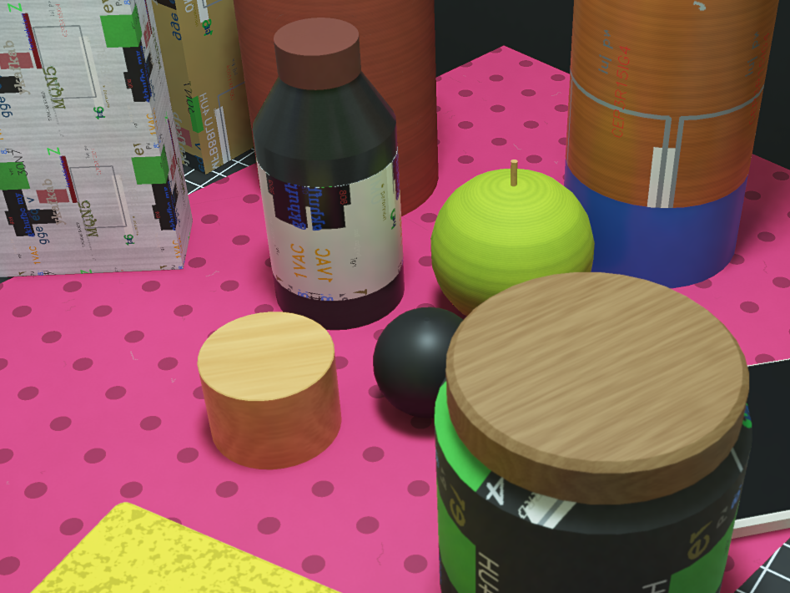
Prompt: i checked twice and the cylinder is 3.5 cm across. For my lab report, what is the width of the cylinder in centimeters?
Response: 3.5 cm

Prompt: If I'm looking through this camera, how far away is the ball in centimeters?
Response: roughly 31.4 cm

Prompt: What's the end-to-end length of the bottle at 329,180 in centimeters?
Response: roughly 9.3 cm

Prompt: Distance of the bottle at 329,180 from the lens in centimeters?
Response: roughly 32.9 cm

